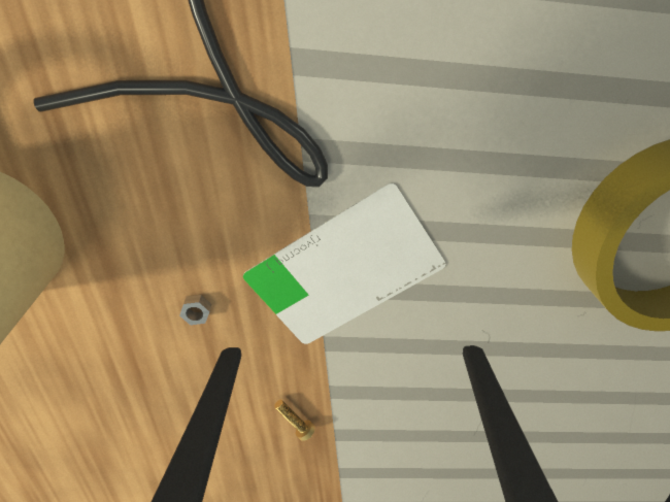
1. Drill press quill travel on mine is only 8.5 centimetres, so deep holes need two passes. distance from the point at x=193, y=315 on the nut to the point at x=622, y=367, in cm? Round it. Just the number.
24
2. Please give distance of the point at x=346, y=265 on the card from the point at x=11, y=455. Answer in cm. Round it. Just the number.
23
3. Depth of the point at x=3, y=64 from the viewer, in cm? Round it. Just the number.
19
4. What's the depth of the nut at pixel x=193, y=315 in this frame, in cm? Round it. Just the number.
25
